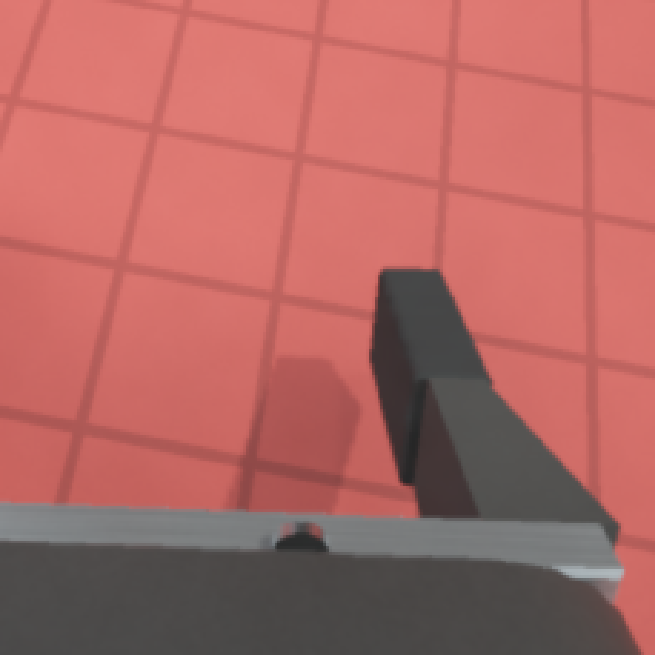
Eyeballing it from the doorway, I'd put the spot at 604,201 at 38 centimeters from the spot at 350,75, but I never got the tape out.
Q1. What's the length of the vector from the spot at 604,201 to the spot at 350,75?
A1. Straight line: 5.7 centimeters.

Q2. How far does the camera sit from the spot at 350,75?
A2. Around 16.4 centimeters.

